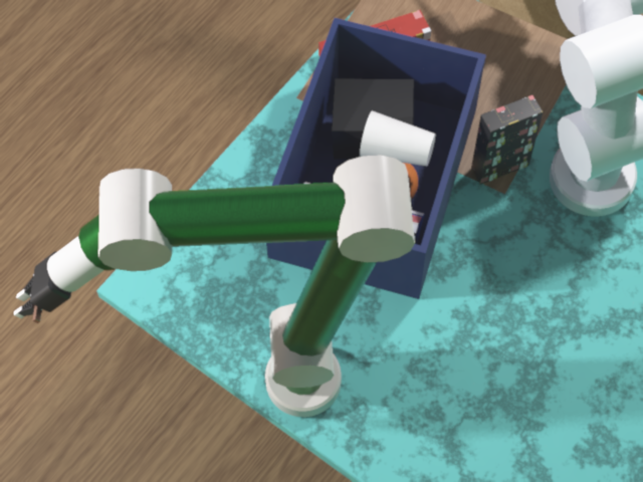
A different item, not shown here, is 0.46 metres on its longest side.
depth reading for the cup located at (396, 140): 2.07 metres.
